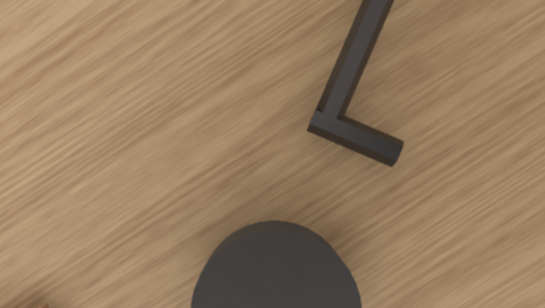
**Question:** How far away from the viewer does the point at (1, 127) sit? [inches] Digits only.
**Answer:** 10

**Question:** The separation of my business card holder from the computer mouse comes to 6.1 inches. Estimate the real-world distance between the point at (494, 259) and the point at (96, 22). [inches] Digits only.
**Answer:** 6

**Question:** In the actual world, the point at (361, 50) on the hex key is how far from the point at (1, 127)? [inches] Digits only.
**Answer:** 5

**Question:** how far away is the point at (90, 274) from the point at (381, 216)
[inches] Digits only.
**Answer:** 4

